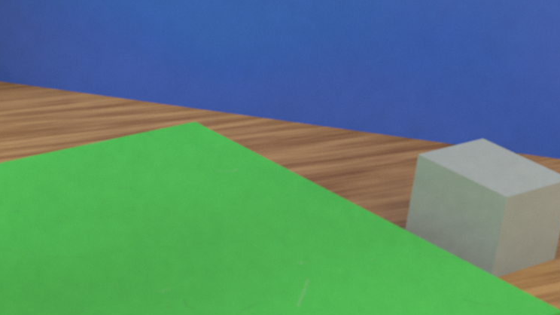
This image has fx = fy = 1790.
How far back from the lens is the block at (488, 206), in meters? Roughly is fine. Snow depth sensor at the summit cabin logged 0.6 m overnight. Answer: About 0.36 m
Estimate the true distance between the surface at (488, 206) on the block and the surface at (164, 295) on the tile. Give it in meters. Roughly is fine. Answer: About 0.07 m
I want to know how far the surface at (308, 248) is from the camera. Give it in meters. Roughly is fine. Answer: About 0.35 m
